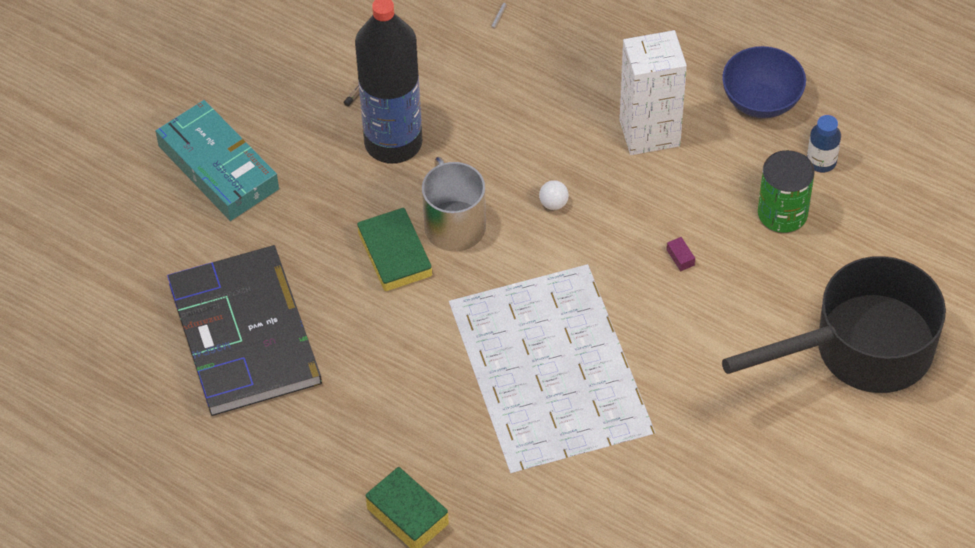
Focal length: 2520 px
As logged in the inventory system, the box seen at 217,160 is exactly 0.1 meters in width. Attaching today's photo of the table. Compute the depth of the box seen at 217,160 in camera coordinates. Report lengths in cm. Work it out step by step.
Real span = 10.0 cm (given)
Opposite edges: (193, 182), (241, 137)
Span in the image = √((241 - 193)² + (182 - 137)²) = 66 px
Depth = focal length · real span / span in the image = 2520 · 10.0 / 66 = 381.8 cm
